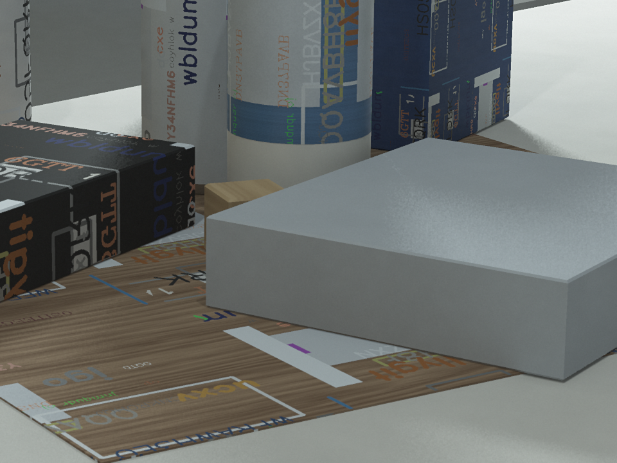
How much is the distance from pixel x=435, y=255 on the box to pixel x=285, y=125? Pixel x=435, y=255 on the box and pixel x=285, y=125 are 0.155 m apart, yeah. 0.155 m
